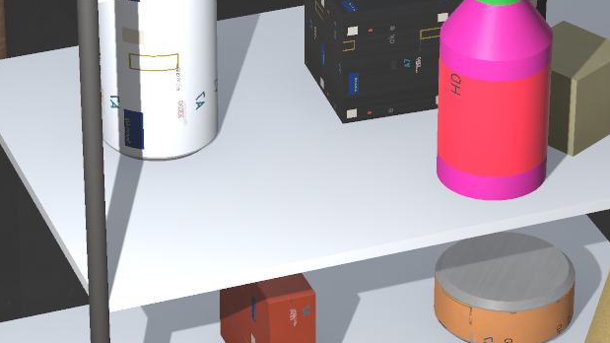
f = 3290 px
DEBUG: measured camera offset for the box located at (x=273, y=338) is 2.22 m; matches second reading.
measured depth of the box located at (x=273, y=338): 2.22 m
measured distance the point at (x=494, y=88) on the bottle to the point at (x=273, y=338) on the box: 0.28 m
